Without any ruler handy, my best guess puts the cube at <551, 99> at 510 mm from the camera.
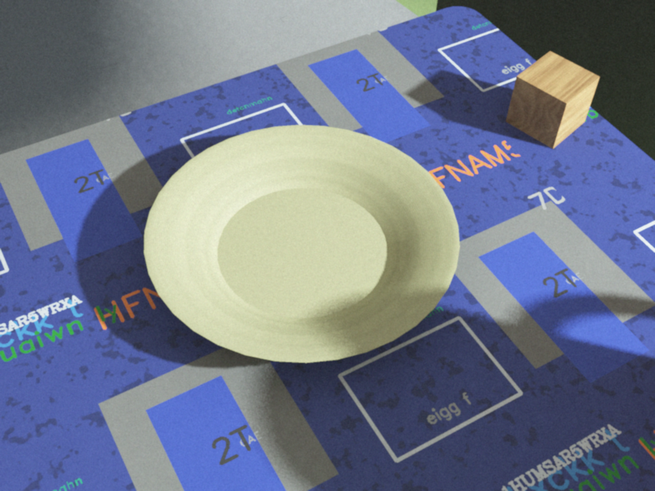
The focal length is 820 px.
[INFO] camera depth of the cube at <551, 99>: 417 mm
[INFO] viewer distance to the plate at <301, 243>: 383 mm
